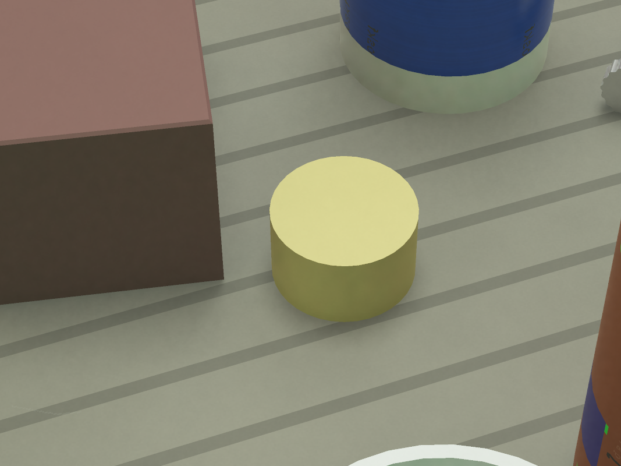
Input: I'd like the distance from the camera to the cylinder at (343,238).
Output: The cylinder at (343,238) sits about 42.2 centimeters away.
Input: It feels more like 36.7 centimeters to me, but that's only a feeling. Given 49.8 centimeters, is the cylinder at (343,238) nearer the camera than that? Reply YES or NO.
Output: YES
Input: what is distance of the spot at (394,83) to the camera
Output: 48.1 centimeters, roughly.
